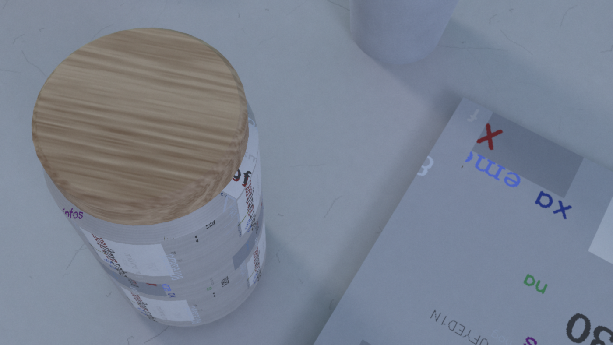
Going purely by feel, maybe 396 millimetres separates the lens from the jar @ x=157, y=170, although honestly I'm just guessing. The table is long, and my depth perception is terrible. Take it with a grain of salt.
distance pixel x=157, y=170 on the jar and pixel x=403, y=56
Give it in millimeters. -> 192
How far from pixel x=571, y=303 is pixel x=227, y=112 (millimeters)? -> 178
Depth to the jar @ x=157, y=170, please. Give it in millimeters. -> 191
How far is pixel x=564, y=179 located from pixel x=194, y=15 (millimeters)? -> 203
